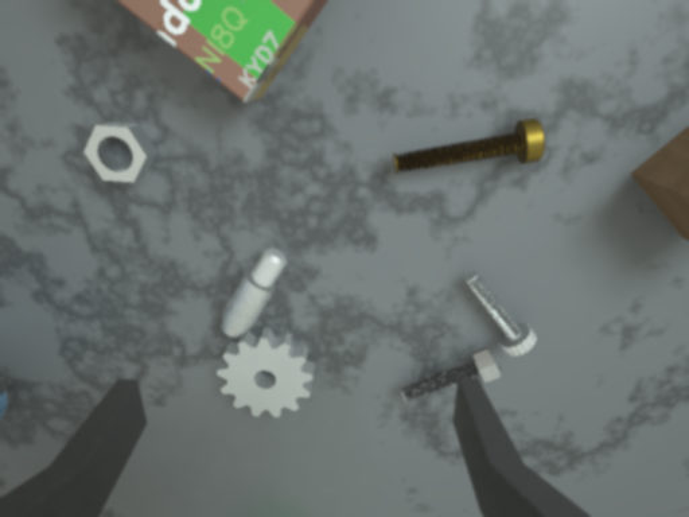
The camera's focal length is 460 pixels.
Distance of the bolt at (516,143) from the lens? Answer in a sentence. The bolt at (516,143) has a depth from the camera of 0.158 metres.
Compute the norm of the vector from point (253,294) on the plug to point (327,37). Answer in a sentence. The segment joining point (253,294) on the plug and point (327,37) has a length of 0.097 metres.
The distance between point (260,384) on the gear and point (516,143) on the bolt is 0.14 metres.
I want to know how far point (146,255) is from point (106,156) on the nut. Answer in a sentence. Going straight from point (106,156) on the nut to point (146,255) covers 0.041 metres.
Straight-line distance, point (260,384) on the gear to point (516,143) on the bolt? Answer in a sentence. The distance from point (260,384) on the gear to point (516,143) on the bolt is 0.14 metres.
